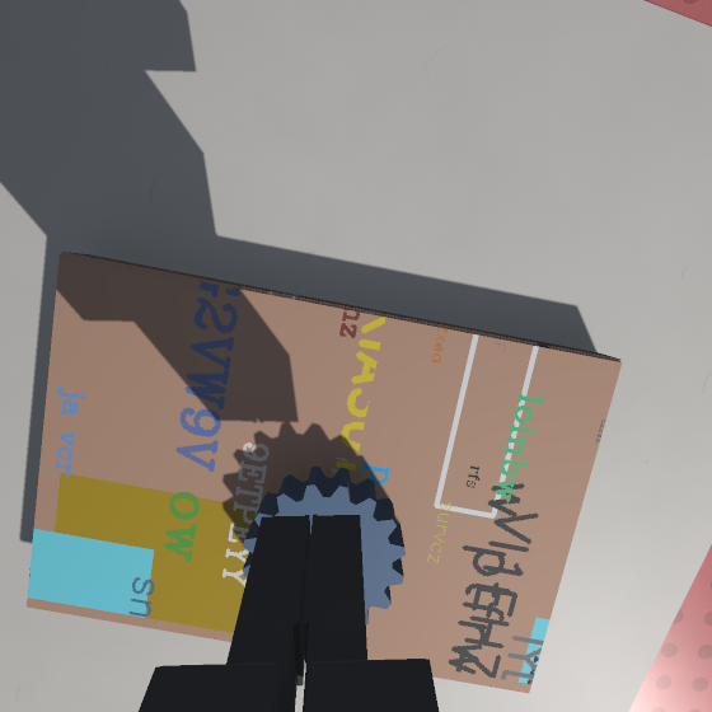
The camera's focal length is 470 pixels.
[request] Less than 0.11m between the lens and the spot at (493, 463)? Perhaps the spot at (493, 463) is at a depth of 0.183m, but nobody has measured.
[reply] No.
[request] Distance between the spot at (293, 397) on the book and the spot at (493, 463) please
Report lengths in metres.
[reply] 0.075m.
